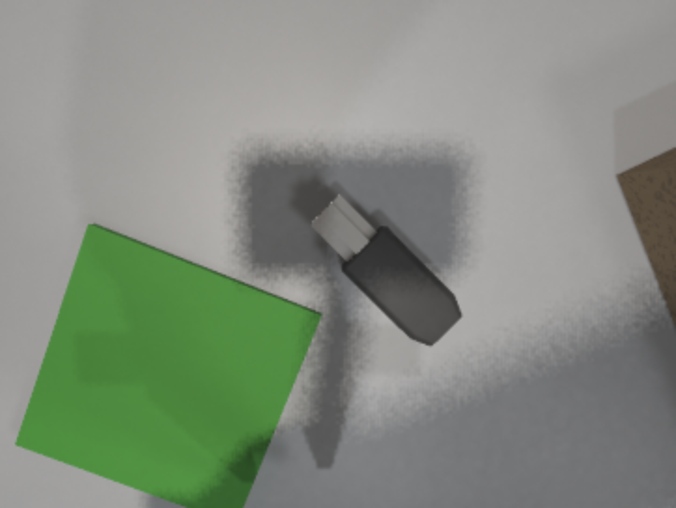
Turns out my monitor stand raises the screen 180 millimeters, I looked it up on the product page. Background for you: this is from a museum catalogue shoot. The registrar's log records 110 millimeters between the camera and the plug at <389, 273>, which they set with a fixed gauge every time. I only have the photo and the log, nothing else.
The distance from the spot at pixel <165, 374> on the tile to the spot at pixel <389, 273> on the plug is 56 millimeters.
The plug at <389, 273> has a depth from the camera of 110 millimeters.
